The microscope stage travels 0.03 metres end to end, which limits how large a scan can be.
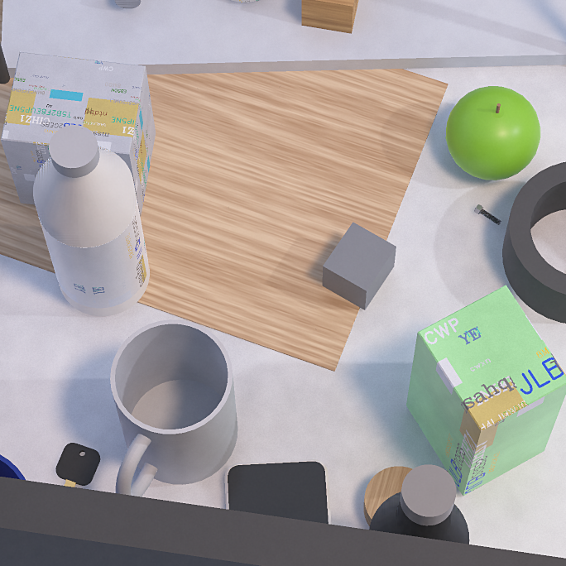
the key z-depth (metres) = 1.26
